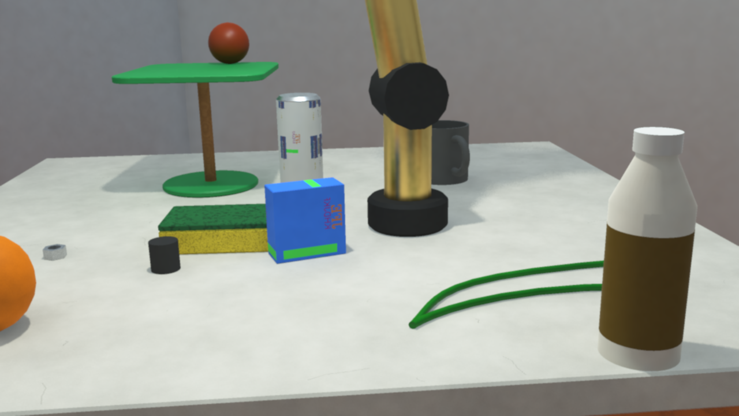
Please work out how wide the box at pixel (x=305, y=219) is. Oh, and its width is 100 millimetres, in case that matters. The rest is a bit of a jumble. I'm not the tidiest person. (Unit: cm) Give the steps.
Actual size: about 10.0 cm (given)
Answer: 10.0 cm
